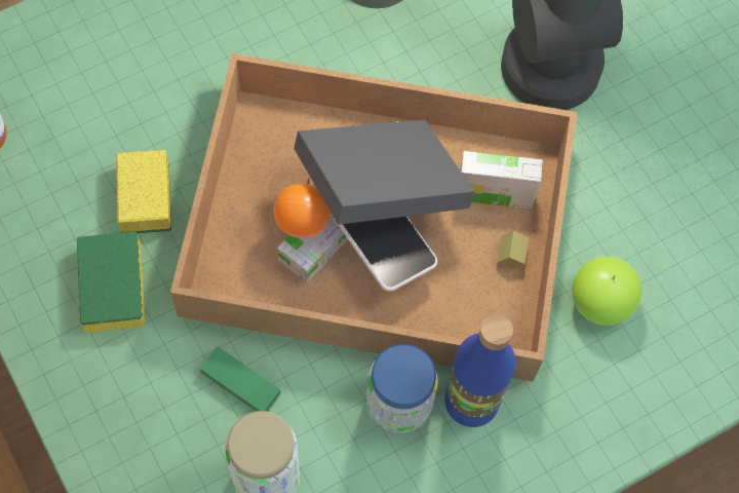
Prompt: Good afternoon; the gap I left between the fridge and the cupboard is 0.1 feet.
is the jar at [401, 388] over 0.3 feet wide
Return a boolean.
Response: false

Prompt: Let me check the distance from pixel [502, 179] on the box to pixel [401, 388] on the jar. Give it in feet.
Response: 0.9 feet

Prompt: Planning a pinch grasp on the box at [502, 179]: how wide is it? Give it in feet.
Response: 0.3 feet

